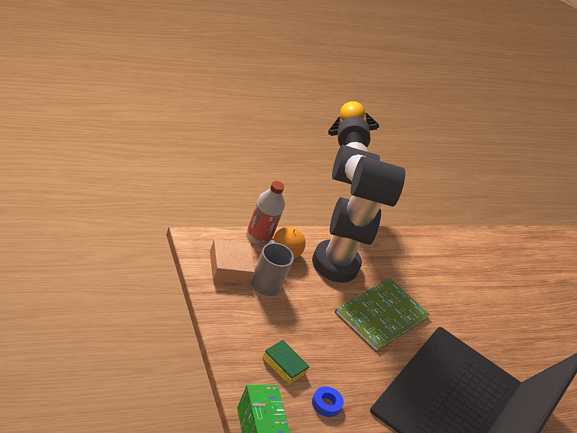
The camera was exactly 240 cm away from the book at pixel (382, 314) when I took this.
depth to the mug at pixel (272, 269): 230 cm
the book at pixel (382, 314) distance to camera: 240 cm
